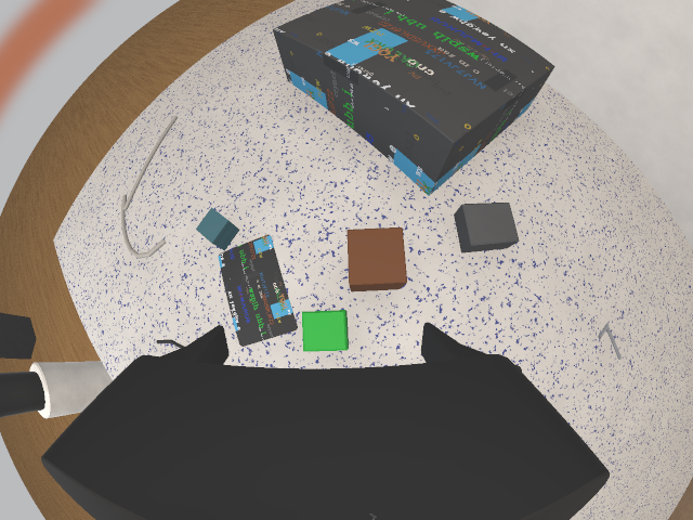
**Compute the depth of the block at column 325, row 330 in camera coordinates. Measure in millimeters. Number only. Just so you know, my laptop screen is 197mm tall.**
187

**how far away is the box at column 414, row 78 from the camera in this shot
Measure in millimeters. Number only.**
170

